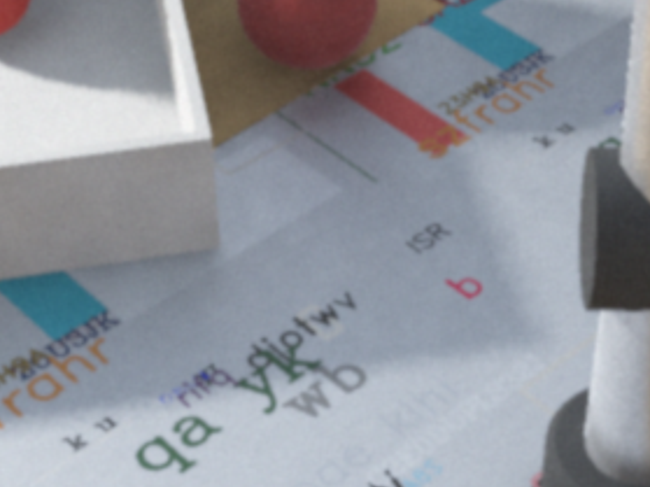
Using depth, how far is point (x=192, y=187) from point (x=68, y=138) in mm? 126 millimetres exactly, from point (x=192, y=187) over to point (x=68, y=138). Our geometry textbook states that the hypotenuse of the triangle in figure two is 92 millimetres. 126
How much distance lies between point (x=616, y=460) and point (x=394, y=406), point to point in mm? 127
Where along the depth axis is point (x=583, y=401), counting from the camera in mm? 753
